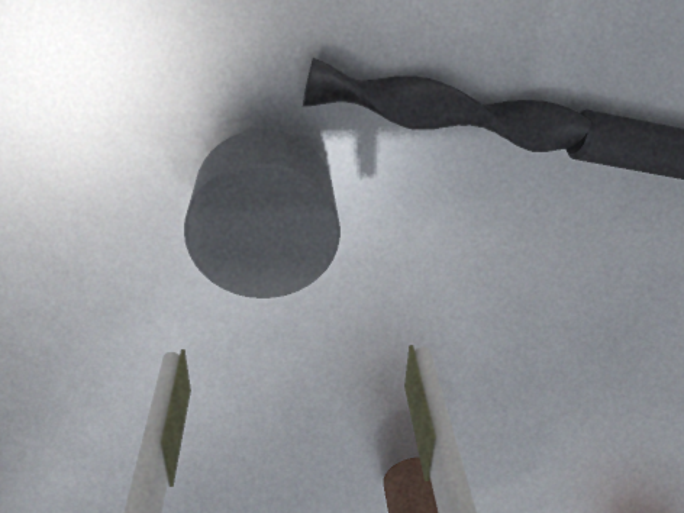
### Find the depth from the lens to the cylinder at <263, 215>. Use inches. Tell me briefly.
Depth: 5.5 in.

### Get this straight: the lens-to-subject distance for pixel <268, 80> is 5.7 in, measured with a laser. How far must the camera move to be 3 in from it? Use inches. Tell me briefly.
Going by the figure you gave, it's 2.7 in.

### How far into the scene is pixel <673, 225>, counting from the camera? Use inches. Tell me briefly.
The camera is 7.1 in from pixel <673, 225>.

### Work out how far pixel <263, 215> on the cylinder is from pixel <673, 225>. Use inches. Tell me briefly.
4.8 in

